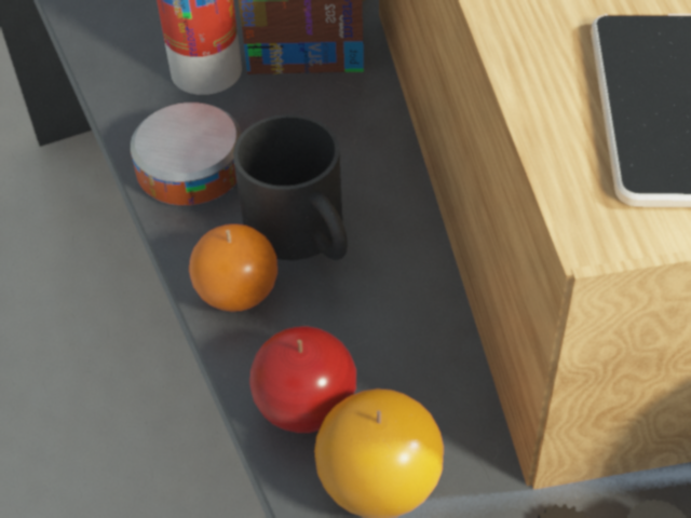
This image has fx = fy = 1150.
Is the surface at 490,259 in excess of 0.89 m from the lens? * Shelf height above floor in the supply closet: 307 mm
no
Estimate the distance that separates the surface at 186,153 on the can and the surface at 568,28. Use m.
0.318
